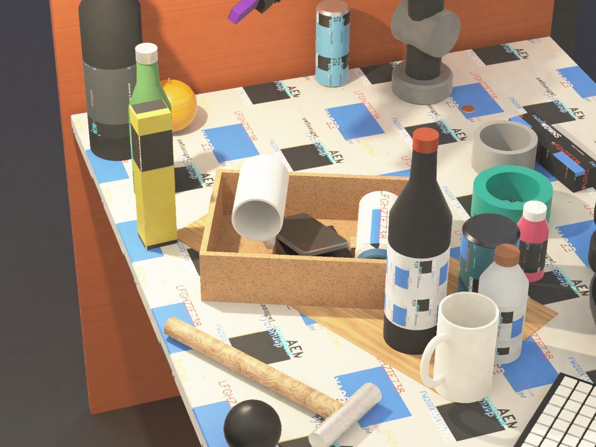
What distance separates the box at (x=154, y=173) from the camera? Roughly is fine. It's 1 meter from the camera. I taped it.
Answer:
1 meter
